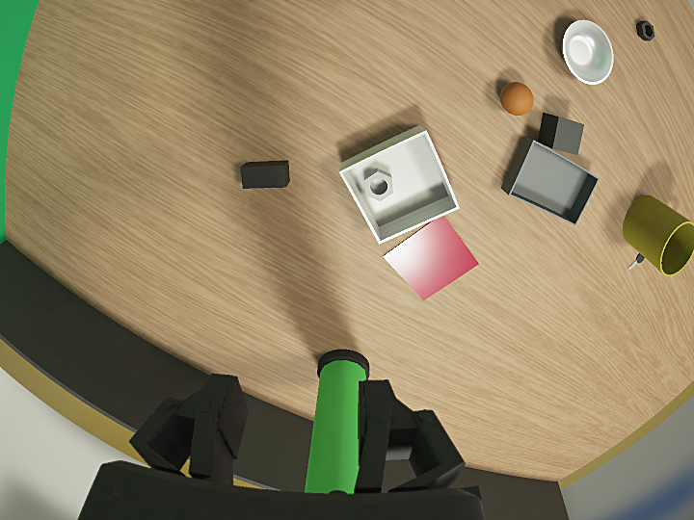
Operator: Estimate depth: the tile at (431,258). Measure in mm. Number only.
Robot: 448
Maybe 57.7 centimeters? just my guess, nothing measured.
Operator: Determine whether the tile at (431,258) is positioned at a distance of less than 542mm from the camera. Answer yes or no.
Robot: Yes
